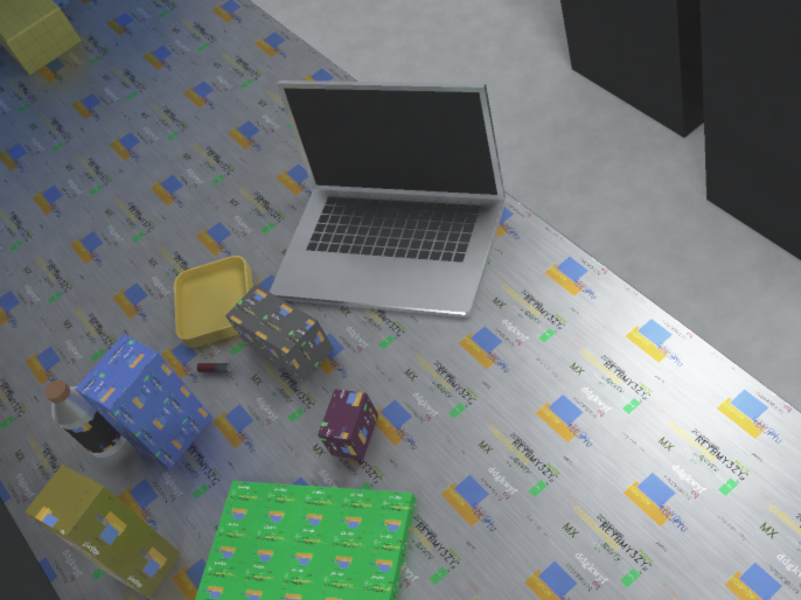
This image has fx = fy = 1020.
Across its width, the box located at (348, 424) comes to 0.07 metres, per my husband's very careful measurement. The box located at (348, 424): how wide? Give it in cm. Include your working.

Real span = 7.0 cm (your figure)
Answer: 7.0 cm
